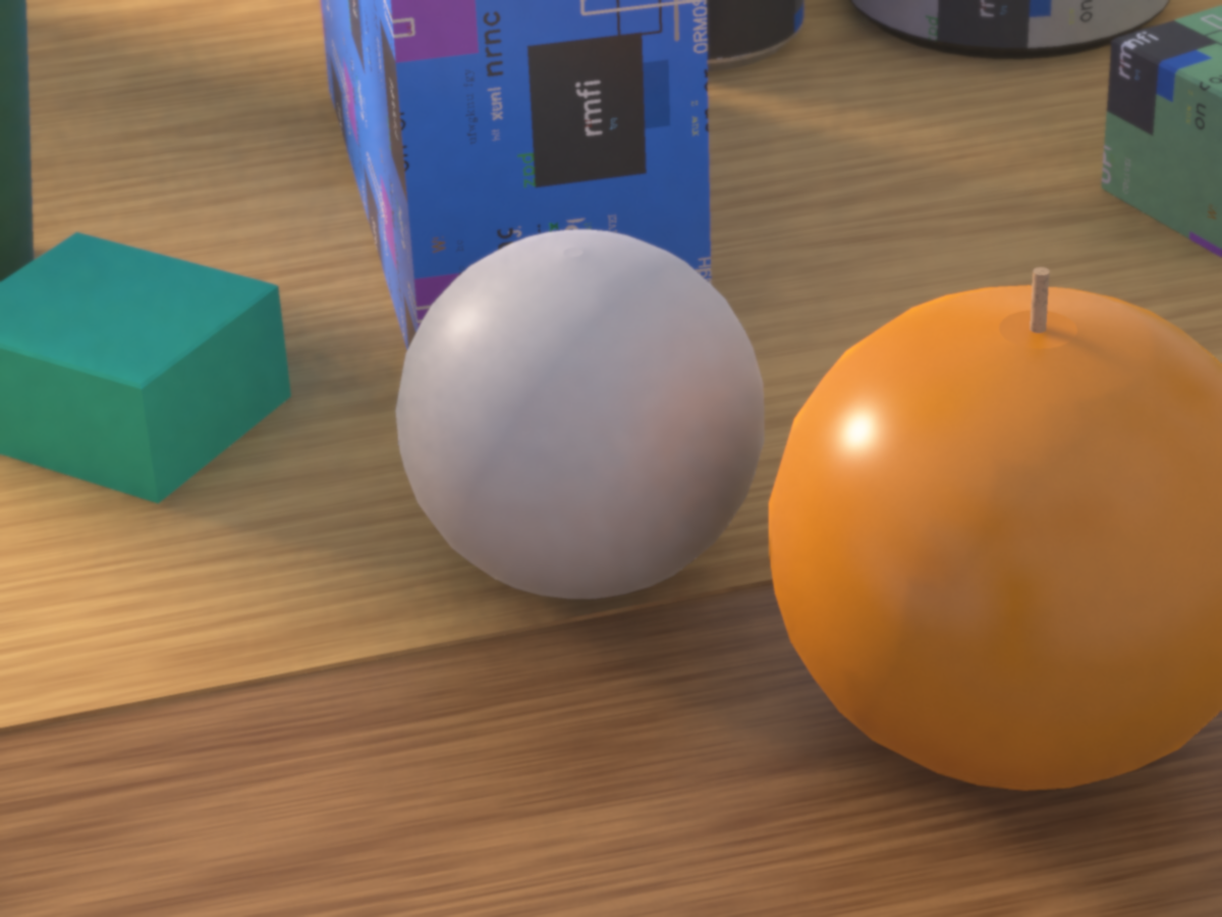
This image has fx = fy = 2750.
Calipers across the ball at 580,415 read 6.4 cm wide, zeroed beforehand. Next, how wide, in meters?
0.064m

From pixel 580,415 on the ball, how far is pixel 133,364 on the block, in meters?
0.108m

